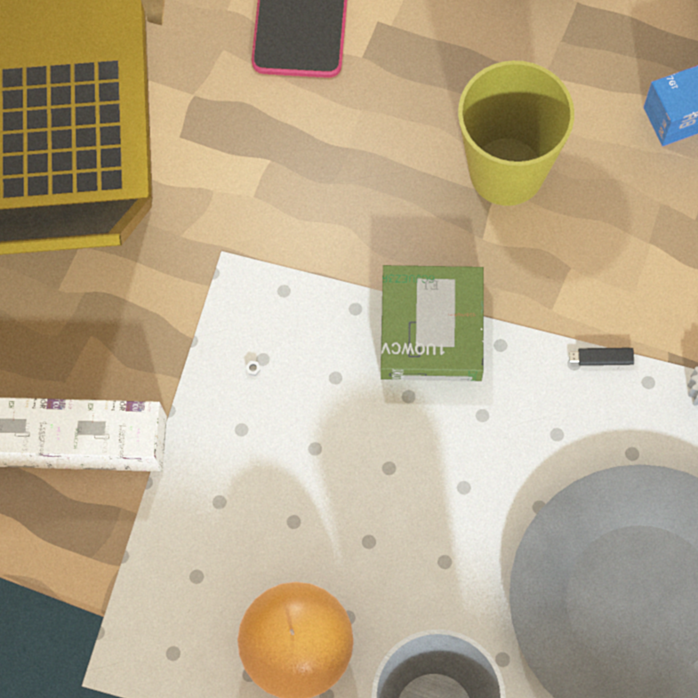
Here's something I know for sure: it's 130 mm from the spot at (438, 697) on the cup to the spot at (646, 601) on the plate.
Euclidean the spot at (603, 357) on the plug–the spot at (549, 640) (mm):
172
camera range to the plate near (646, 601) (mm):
898
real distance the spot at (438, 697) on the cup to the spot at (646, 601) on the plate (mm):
130
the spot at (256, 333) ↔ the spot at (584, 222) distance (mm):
213
